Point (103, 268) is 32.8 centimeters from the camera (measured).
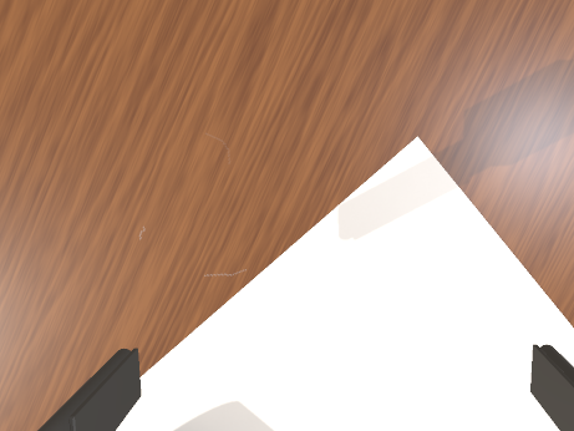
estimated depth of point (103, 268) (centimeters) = 32.8
